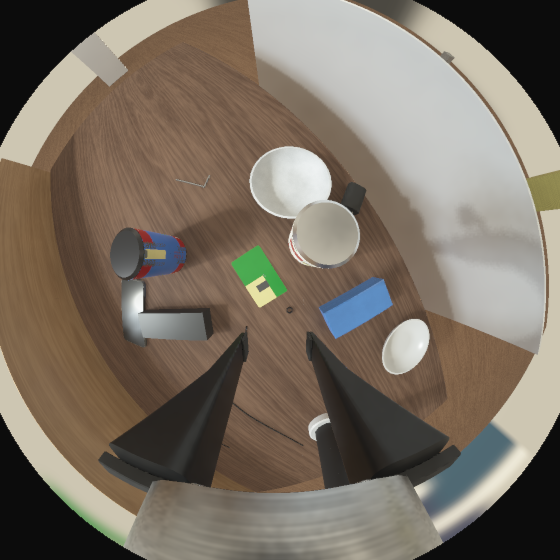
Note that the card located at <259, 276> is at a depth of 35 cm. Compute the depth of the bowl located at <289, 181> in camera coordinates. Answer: approximately 32.8 cm
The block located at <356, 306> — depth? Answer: approximately 30.7 cm
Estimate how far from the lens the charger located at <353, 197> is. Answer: approximately 30.7 cm
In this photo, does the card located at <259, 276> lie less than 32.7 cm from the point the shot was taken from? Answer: no
